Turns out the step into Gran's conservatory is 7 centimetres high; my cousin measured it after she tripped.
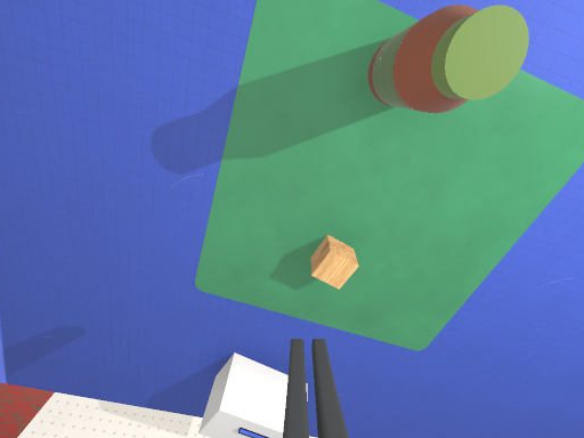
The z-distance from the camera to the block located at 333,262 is 24 centimetres.
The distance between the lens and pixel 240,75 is 21 centimetres.
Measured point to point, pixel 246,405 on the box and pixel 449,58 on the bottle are 34 centimetres apart.
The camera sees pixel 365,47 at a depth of 20 centimetres.
